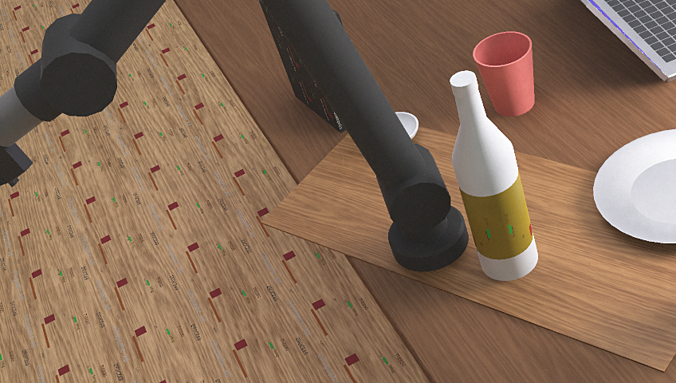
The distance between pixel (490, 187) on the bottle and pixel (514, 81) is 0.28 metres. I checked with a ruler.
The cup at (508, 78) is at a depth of 1.29 metres.
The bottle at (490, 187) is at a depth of 1.05 metres.
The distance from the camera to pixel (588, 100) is 1.31 metres.
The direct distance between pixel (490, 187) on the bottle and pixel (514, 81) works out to 0.28 metres.
